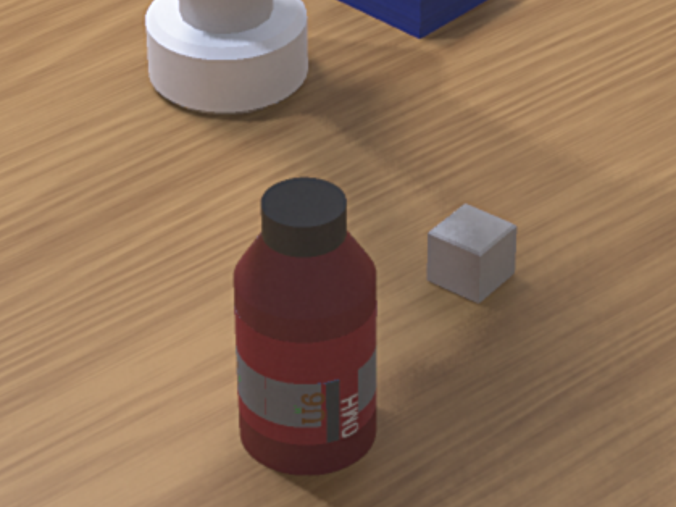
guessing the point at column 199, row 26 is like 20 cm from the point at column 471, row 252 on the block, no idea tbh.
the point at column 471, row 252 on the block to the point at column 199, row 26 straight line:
18.8 cm
